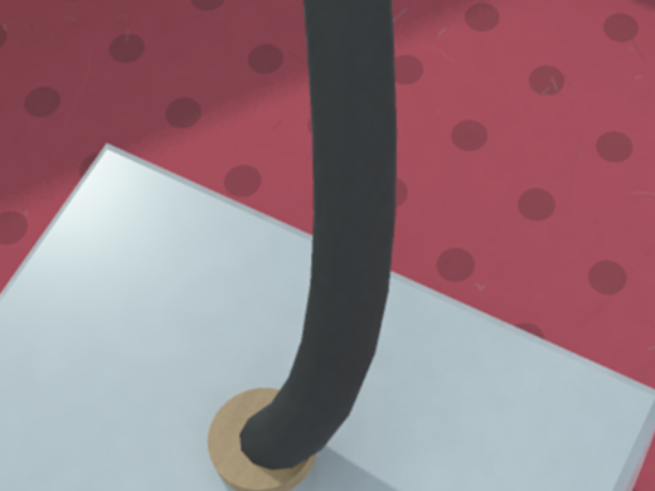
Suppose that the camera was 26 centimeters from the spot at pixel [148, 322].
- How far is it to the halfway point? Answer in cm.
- 13 centimeters
